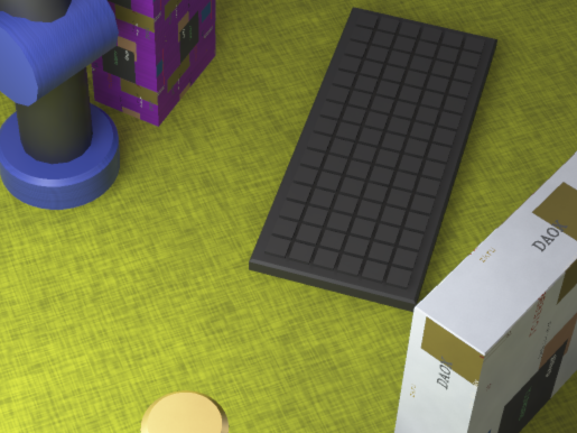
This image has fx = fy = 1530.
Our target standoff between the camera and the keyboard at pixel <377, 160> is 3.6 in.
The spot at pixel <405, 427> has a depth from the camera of 40 in.
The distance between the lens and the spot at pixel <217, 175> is 48.4 in.
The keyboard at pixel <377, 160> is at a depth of 48.1 in.
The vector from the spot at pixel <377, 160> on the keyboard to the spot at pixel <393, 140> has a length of 1.1 in.
